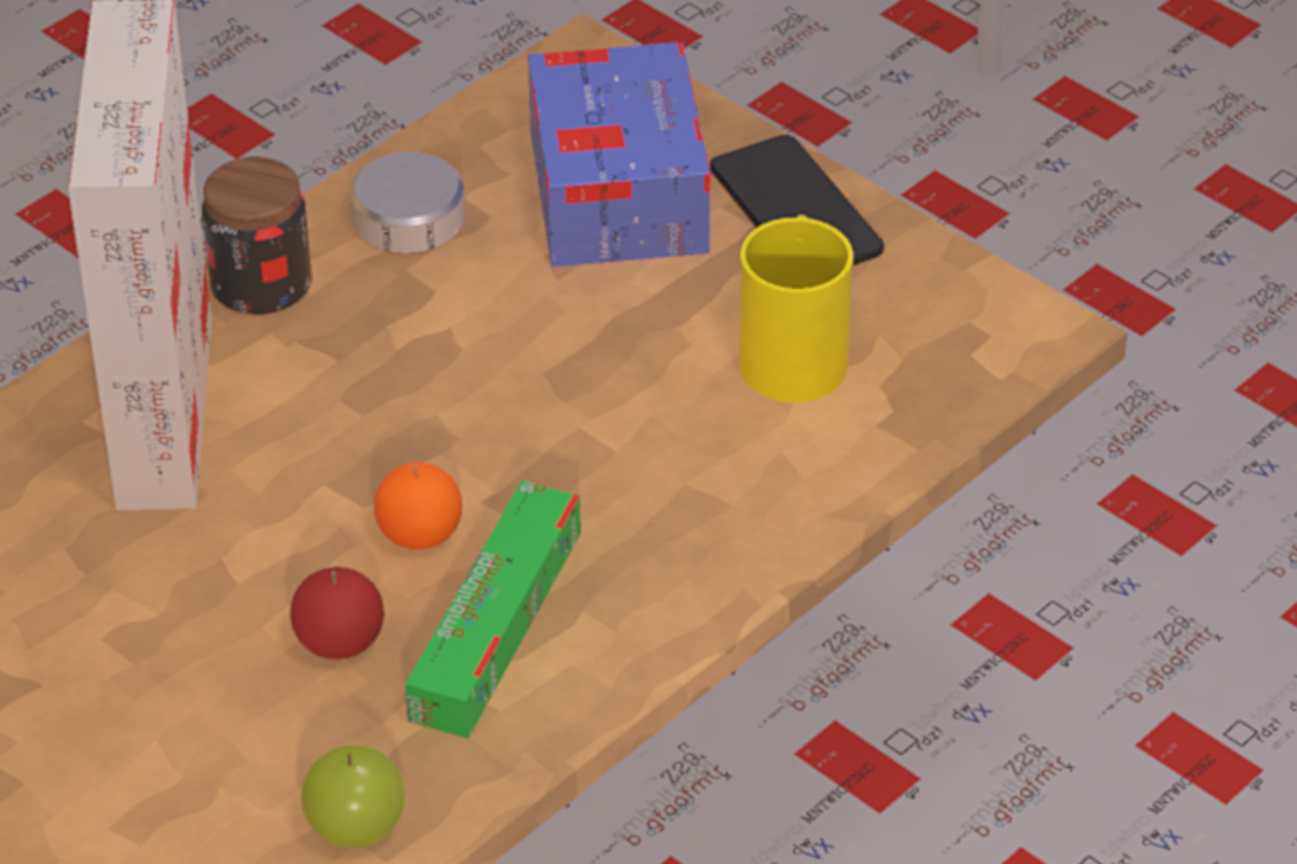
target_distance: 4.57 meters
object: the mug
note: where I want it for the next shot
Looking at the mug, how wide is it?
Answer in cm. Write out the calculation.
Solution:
Depth ≈ 264.1 cm
Endpoints: (741, 307), (849, 310)
Apparent span = √((849 − 741)² + (310 − 307)²) = 108 px
Focal length ≈ 3750 px
Real span = depth × apparent span ÷ focal length = 264.1 × 108 ÷ 3750 = 7.6 cm
